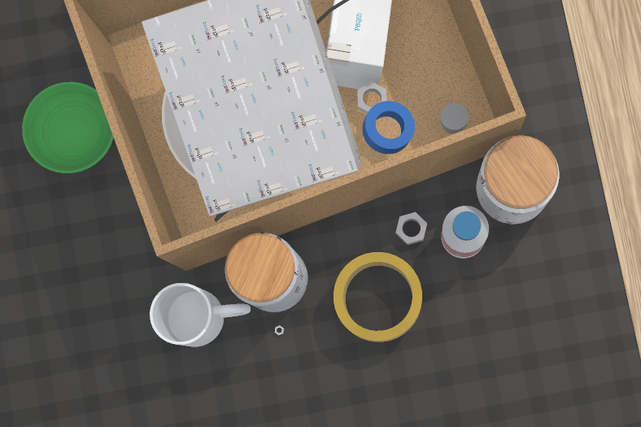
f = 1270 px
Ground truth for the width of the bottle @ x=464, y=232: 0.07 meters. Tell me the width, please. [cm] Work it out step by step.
Physical size = 7.0 cm (from the question)
So the width is 7.0 cm.
